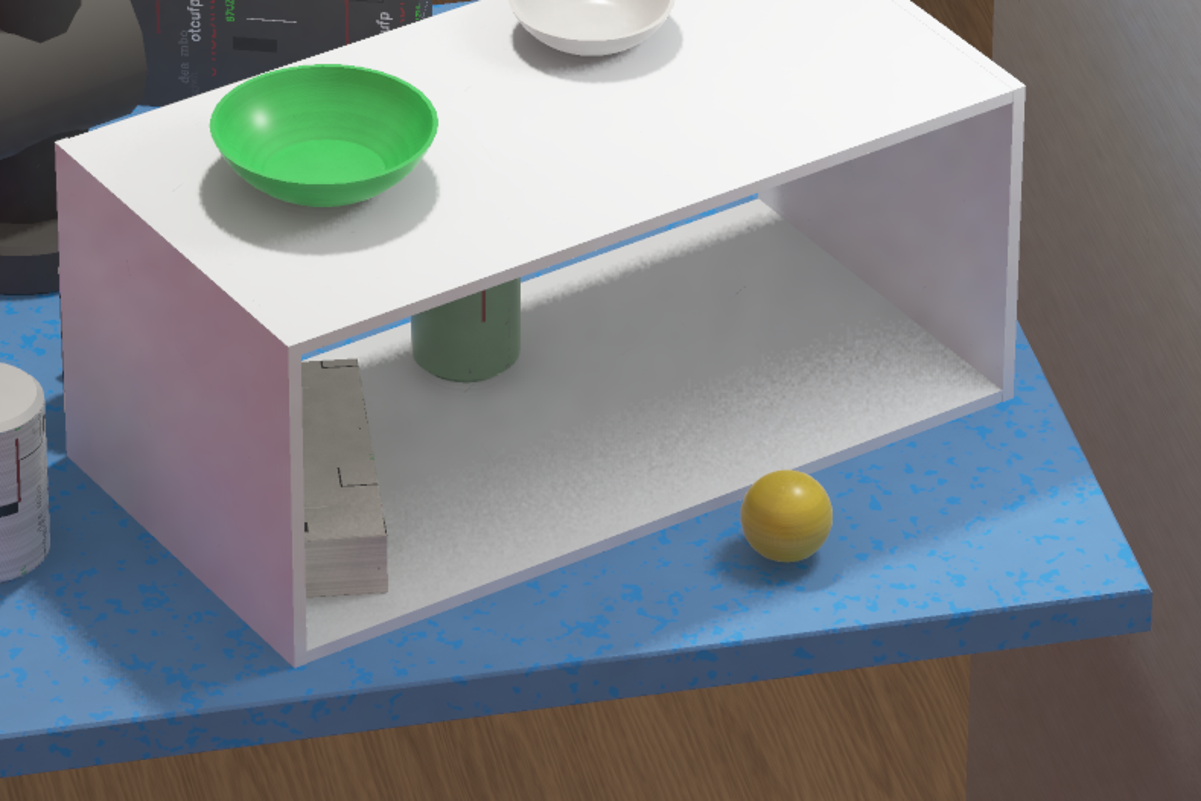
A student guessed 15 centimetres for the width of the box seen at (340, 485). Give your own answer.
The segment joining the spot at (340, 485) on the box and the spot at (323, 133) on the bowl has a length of 20 centimetres.
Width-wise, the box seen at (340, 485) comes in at 4 centimetres.
